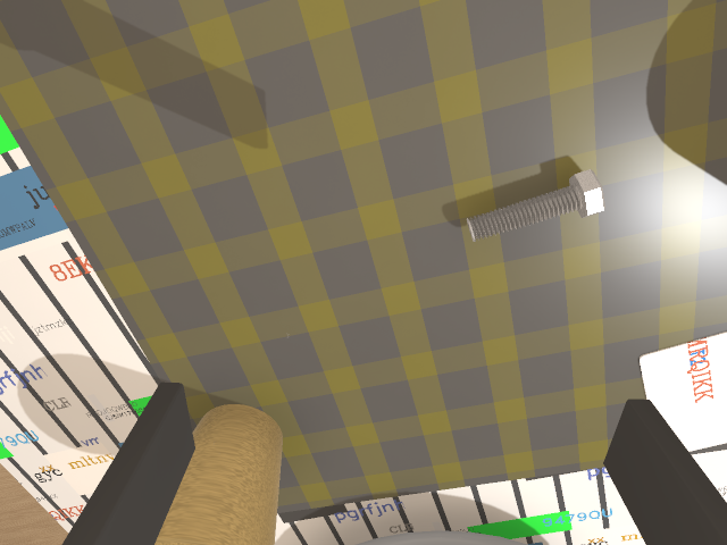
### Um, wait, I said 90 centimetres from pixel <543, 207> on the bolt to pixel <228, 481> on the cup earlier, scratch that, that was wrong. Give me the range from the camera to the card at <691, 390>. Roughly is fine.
about 27 centimetres

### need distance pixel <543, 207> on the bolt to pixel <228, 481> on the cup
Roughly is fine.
about 20 centimetres

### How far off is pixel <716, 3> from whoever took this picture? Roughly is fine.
about 18 centimetres

